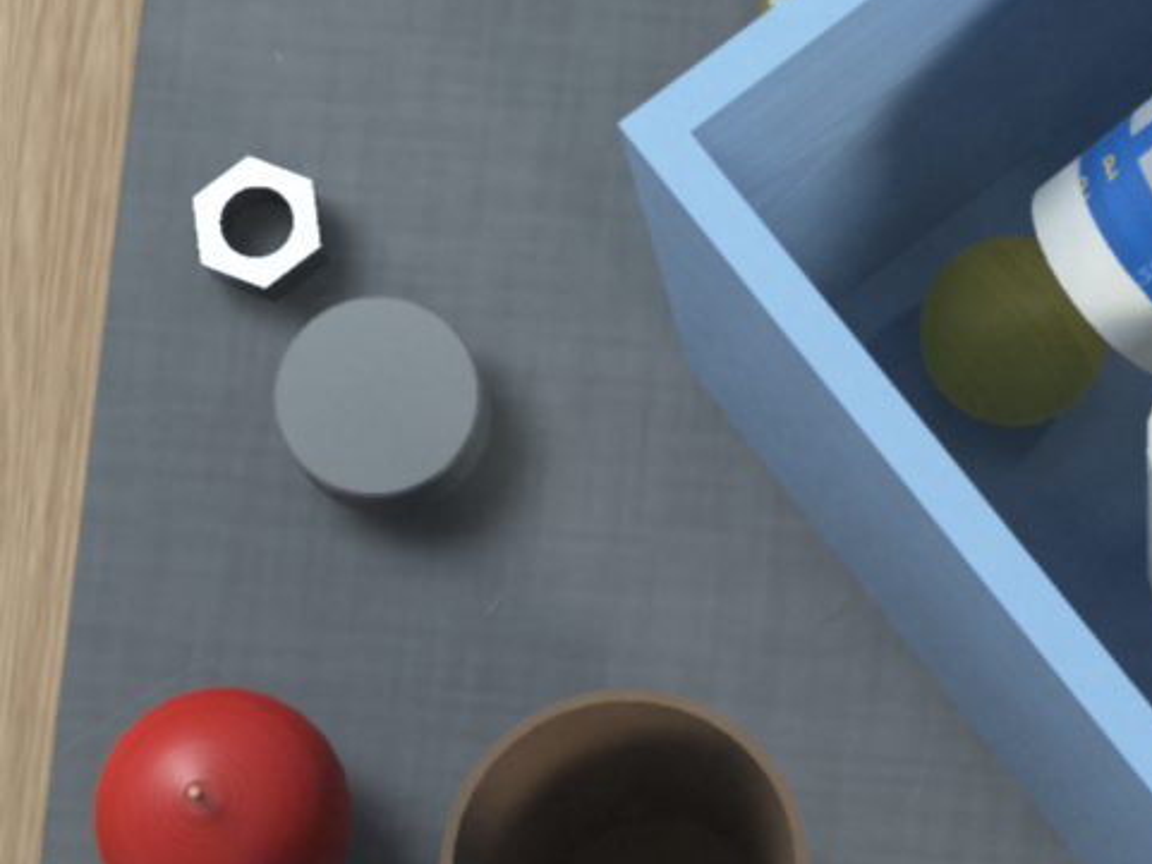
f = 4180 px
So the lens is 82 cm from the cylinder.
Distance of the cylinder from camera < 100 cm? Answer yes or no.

yes

